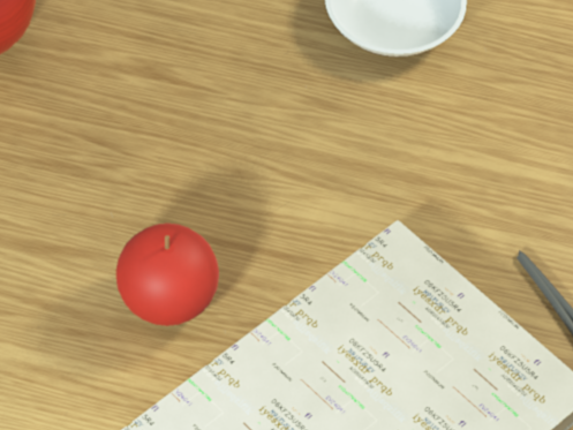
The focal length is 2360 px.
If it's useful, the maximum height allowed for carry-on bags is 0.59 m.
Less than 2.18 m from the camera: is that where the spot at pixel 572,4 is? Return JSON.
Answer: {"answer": true}
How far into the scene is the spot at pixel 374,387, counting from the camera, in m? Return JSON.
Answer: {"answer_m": 1.33}
